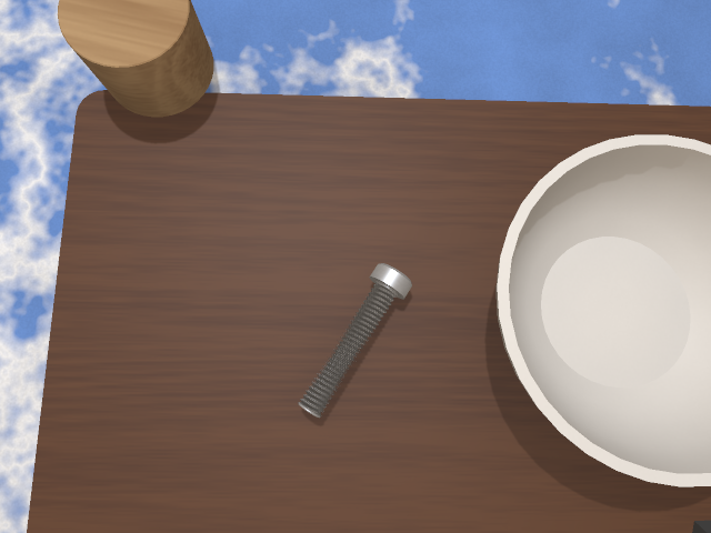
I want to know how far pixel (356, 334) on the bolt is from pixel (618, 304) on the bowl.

About 8.2 cm apart.

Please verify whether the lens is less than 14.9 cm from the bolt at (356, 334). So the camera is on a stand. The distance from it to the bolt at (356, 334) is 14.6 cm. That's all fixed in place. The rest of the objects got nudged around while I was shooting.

yes

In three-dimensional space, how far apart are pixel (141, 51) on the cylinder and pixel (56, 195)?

I get 5.7 cm.

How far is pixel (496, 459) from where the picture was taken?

15 cm.

